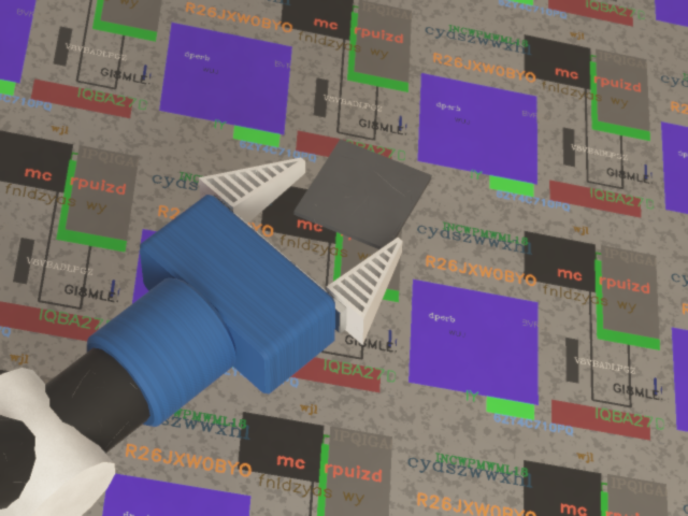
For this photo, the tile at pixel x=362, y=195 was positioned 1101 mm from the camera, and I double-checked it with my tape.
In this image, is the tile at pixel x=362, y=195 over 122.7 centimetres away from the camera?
nope
